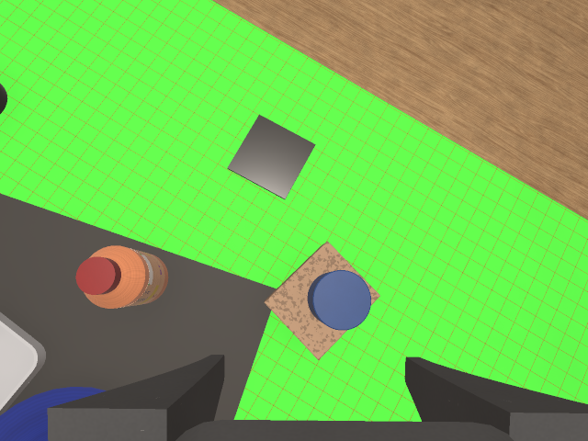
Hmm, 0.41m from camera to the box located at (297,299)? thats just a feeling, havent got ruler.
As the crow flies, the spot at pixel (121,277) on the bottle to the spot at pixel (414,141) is 0.358m.
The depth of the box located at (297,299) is 0.367m.
